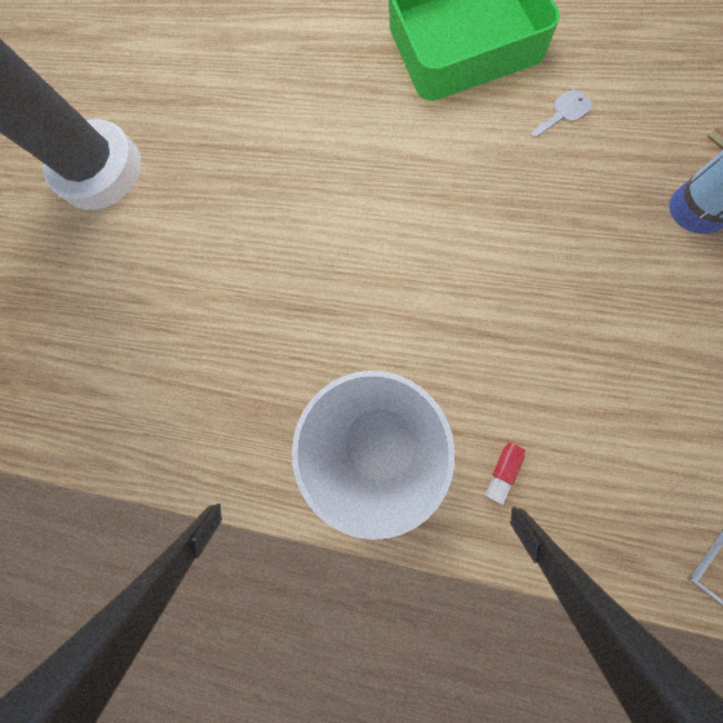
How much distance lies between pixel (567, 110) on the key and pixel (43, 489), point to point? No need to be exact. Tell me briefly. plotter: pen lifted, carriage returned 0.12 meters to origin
~1.78 meters
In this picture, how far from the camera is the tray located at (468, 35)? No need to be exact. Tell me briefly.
0.33 meters, roughly.
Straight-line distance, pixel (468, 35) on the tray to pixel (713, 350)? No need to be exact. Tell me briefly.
0.36 meters or so.
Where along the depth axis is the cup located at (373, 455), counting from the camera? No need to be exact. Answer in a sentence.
Its depth is about 0.26 meters.
